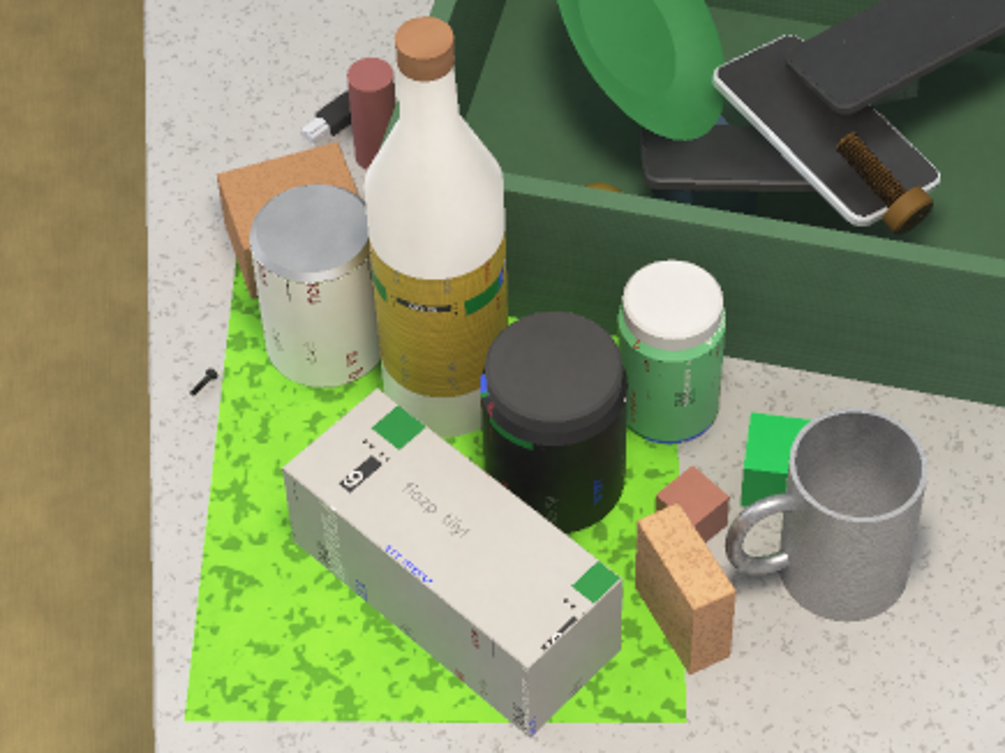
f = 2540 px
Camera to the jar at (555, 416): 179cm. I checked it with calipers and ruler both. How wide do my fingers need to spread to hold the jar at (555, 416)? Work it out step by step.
Distance = 179.0 cm (given)
Edges: (484, 422), (624, 422)
Span in the image = 624 - 484 = 140 px
Physical span = distance * span in the image / focal length = 179.0 * 140 / 2540 = 9.9 cm
